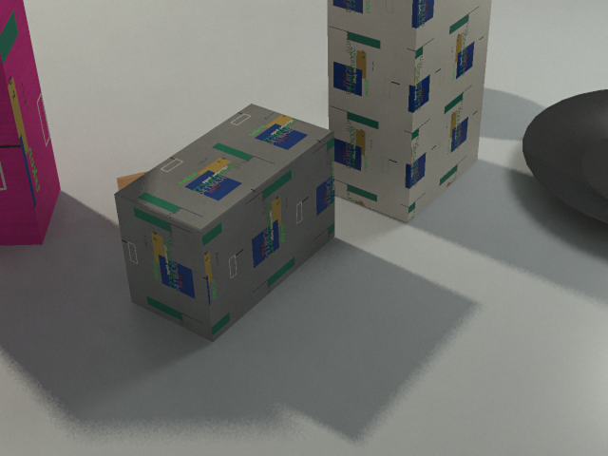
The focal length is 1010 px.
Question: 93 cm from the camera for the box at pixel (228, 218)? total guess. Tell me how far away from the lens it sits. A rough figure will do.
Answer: Roughly 53 cm from the viewpoint.

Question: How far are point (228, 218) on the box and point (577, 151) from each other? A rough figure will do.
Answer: 29 cm

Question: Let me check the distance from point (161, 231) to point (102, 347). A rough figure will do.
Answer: About 8 cm apart.

